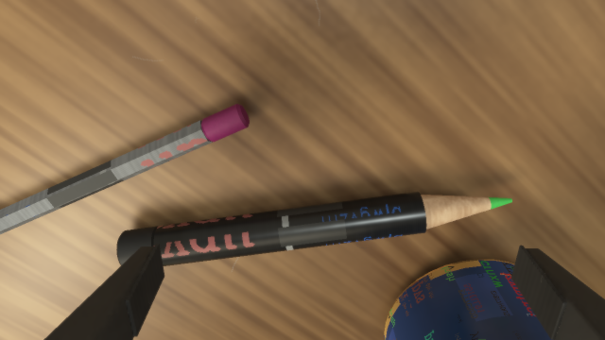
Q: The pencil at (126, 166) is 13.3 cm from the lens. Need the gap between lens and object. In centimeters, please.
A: It's 13.3 cm away.
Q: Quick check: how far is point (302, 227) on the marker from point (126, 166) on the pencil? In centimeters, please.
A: I get 5.8 cm.
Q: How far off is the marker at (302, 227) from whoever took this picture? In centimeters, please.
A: It's 13.7 cm away.
